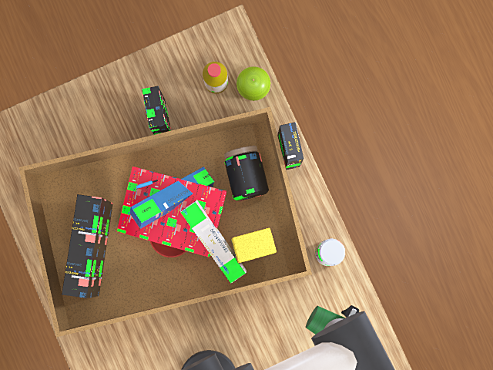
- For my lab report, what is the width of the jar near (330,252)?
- roughly 7 centimetres
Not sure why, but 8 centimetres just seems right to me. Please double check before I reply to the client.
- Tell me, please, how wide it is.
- roughly 7 centimetres
